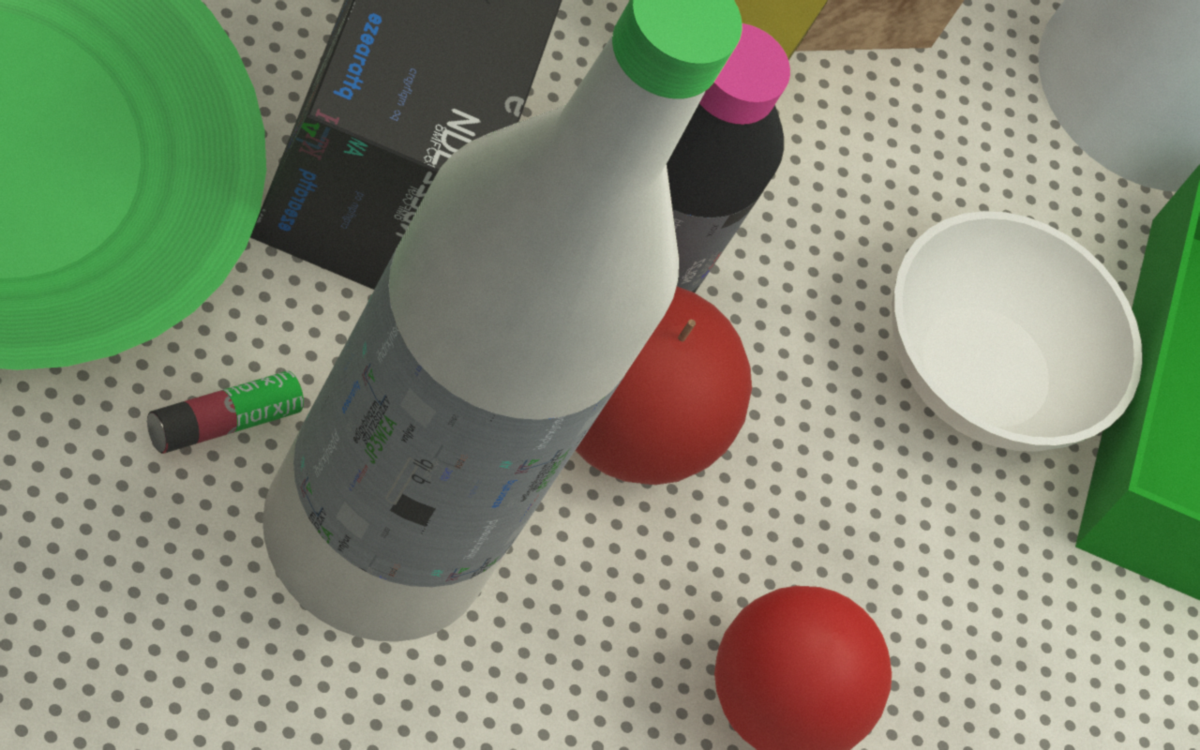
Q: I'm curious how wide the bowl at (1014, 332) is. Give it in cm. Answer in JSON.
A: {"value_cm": 9.2}
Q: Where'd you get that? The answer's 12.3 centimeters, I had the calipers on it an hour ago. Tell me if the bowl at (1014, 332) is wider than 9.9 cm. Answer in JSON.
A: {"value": true}
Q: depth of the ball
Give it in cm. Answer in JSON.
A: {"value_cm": 161.9}
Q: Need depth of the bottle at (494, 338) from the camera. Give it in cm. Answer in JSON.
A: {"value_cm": 143.7}
